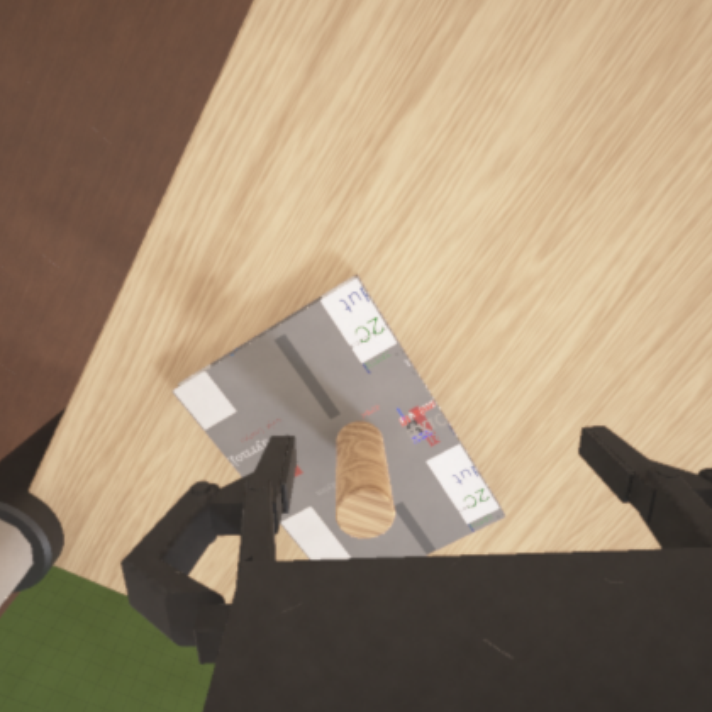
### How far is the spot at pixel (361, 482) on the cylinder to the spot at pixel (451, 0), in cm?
27

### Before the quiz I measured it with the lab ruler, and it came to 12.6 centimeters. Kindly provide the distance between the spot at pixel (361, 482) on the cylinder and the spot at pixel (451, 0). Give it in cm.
12.6

